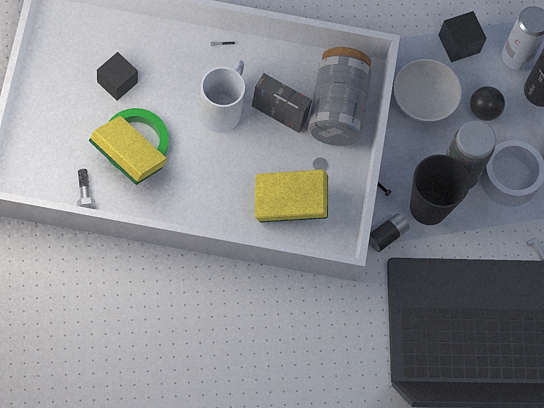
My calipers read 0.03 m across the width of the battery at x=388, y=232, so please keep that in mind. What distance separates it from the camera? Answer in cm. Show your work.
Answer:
Actual size ≈ 3.0 cm (from the question)
Edges: (381, 224), (394, 240)
Size in the image = √((394 - 381)² + (240 - 224)²) = 21 px
Focal length ≈ 1660 px
Distance = focal length · actual size / size in the image = 1660 · 3.0 / 21 = 237.1 cm
